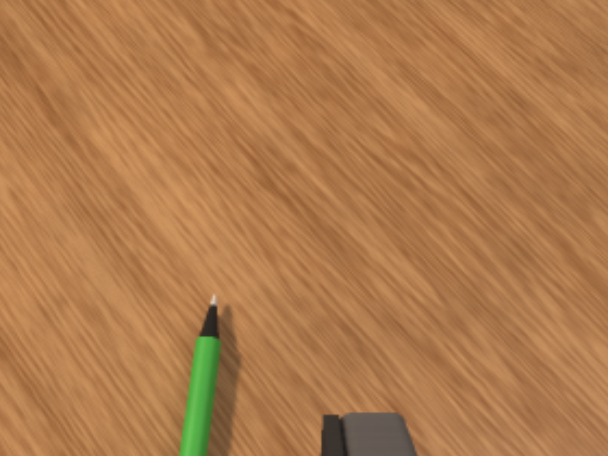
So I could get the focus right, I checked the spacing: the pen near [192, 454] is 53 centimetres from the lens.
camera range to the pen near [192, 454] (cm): 53
